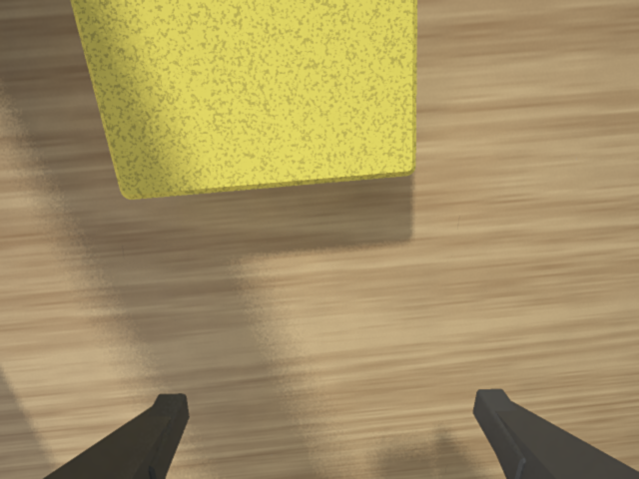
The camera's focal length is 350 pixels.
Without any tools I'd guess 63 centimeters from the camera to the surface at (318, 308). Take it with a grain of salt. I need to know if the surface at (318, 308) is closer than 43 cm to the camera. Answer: Yes.
